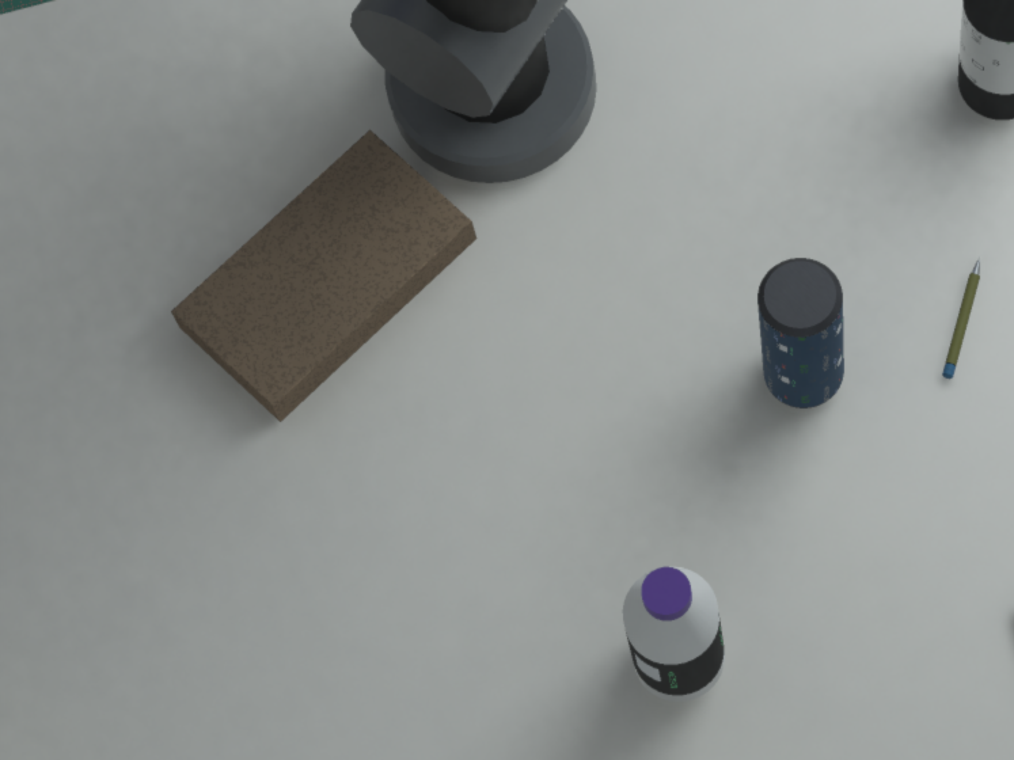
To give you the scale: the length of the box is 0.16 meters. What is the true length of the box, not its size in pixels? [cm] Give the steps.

Actual size = 16.0 cm (given)
There's nothing to calculate: the length is 16.0 cm.
